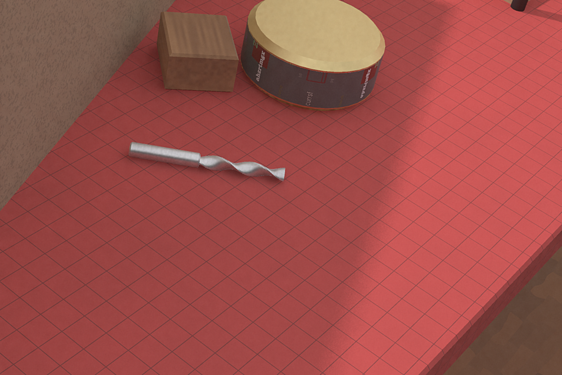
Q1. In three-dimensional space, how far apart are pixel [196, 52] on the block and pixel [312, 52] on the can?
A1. about 67 mm

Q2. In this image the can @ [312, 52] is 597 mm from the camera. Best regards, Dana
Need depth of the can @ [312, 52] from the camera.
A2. 597 mm

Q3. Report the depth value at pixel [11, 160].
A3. about 492 mm

